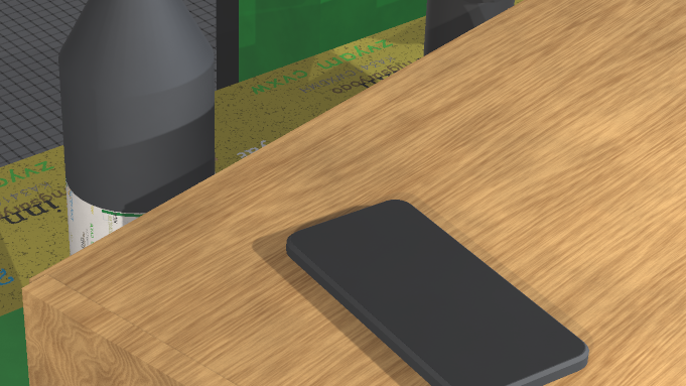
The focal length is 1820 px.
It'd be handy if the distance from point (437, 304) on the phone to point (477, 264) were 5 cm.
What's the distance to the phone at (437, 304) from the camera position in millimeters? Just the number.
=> 792
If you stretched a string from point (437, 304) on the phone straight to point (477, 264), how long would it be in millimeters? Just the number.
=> 37
